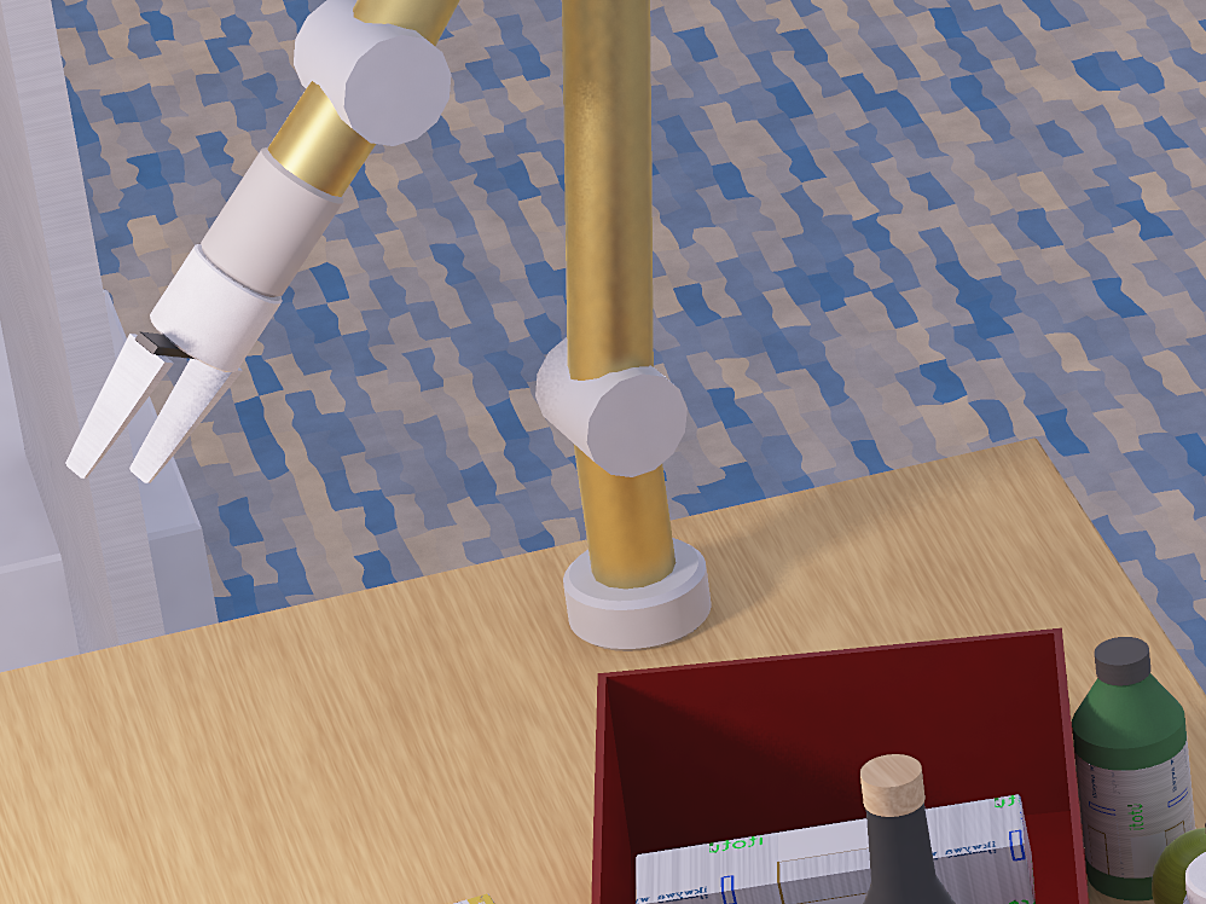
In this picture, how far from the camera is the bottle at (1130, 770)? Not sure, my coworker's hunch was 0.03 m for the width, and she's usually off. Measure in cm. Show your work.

Physical span ≈ 6.1 cm
Edges: (1077, 773), (1188, 763)
Span in pixels = √((1188 - 1077)² + (773 - 763)²) = 111 px
Focal length ≈ 6460 px
Depth = focal length · physical span / span in pixels = 6460 · 6.1 / 111 = 355.0 cm
